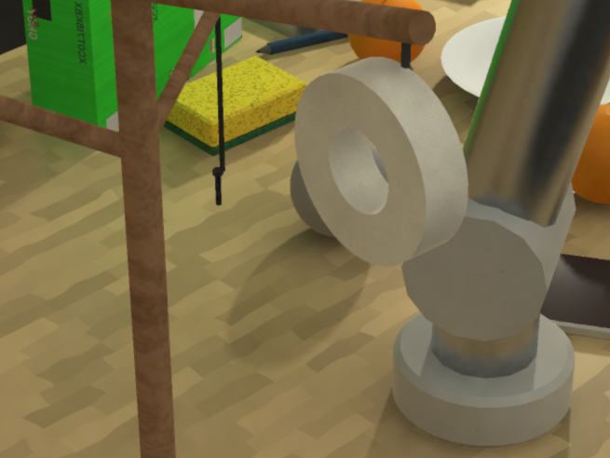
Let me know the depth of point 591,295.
~118.7 cm
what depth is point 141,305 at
~86.6 cm
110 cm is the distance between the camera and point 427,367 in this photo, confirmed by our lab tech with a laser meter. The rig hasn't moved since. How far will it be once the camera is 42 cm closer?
68 cm
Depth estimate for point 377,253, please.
~68.3 cm
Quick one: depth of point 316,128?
~68.7 cm
